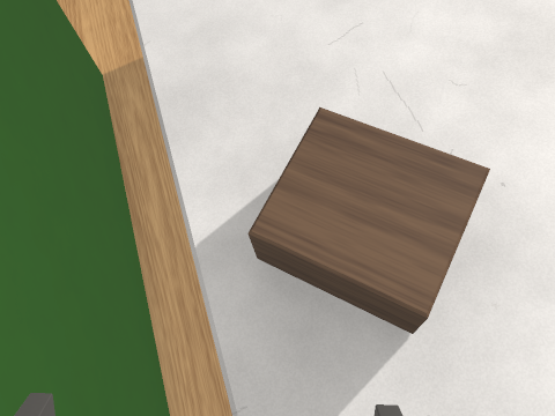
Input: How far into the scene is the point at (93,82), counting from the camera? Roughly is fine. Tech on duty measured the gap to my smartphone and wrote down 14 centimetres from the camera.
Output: 124 centimetres
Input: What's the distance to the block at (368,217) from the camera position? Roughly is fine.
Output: 16 centimetres
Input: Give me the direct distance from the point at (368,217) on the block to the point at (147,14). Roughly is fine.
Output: 15 centimetres
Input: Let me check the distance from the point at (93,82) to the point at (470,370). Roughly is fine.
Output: 126 centimetres
